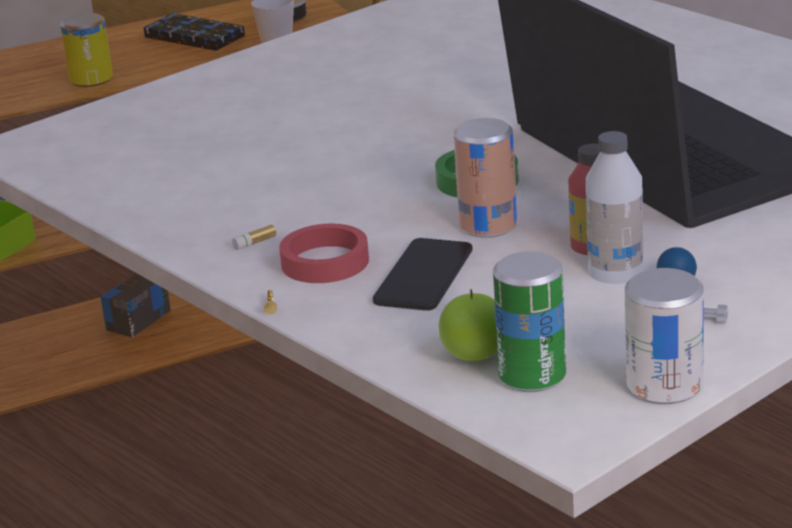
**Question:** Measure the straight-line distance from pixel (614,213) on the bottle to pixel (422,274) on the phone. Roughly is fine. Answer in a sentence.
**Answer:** My estimate is 22 centimetres.

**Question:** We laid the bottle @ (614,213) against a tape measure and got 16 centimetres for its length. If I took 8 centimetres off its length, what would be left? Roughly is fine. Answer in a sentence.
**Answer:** Going by the figure you gave, it's 8 centimetres.

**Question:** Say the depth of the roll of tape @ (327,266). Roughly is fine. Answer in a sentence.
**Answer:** The camera is 188 centimetres from the roll of tape @ (327,266).

